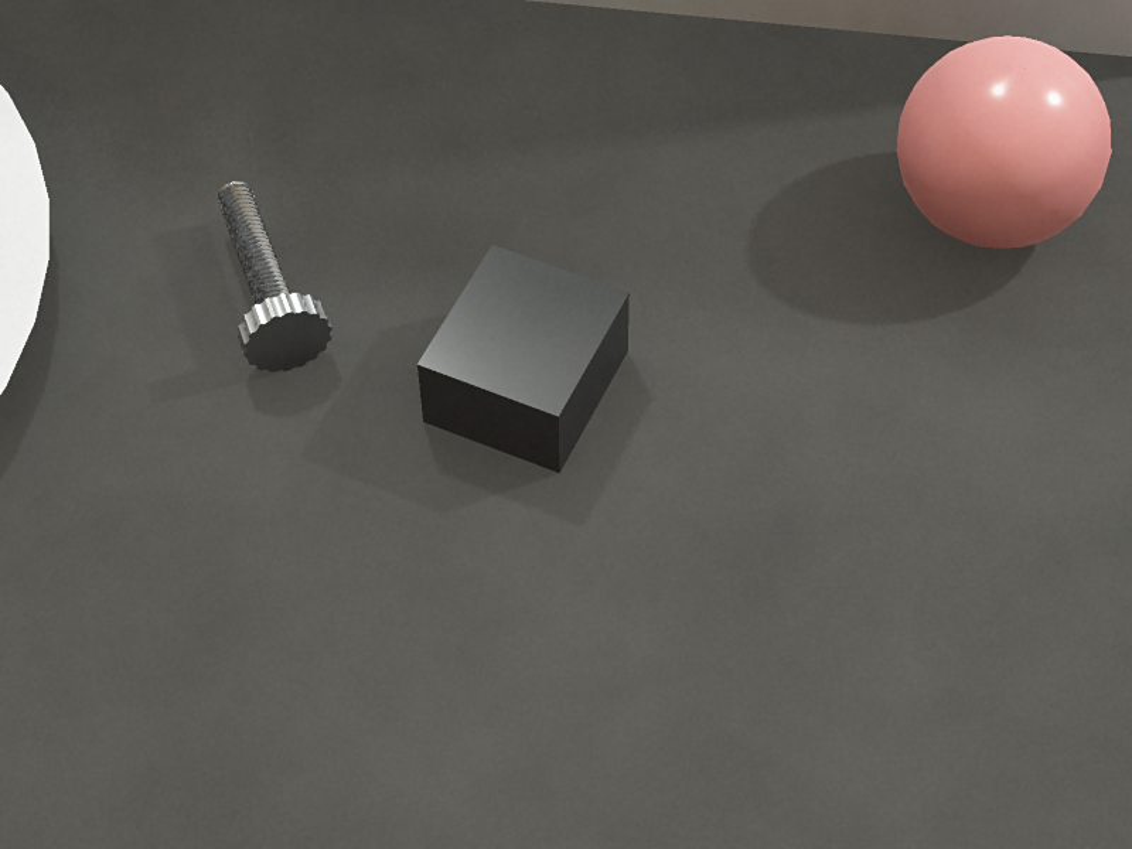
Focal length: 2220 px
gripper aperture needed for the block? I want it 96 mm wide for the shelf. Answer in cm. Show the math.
Depth ≈ 57.5 cm
Edge pixels: (442, 325), (606, 387)
Span in pixels = √((606 - 442)² + (387 - 325)²) = 175 px
True span = depth × span in pixels / focal length = 57.5 × 175 / 2220 = 4.5 cm
